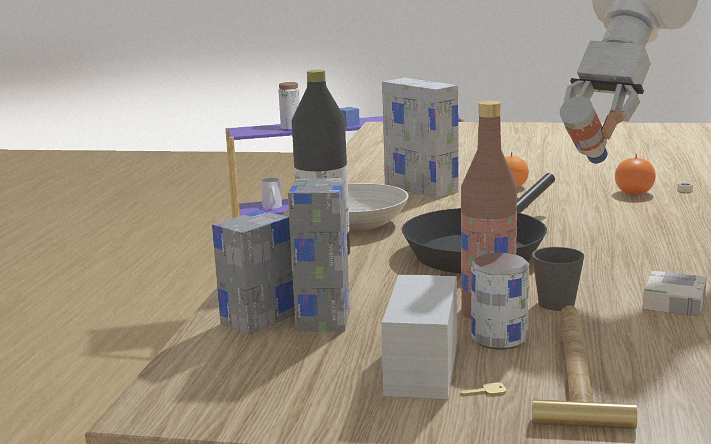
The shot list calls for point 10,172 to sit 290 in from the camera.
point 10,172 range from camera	238.4 in
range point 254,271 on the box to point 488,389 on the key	14.3 in
